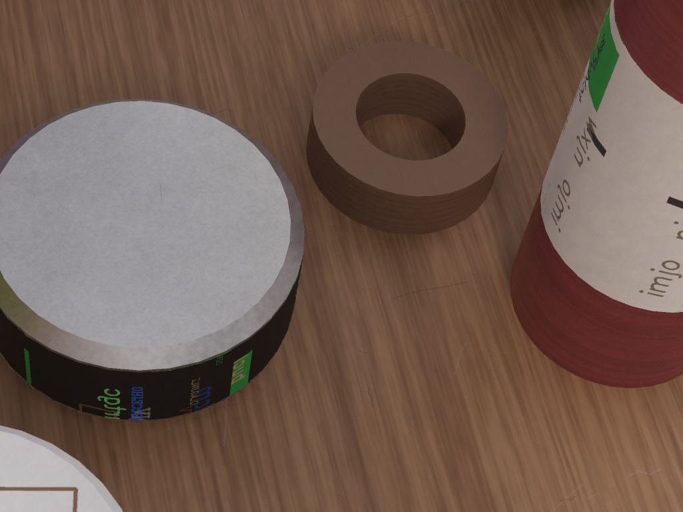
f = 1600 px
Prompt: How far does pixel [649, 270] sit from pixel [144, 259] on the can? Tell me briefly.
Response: Close to 5 inches.

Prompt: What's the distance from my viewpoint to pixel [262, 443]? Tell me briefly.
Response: About 16.5 inches.

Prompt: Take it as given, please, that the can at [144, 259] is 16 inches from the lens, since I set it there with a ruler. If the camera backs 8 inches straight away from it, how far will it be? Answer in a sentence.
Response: It works out to 24 inches.

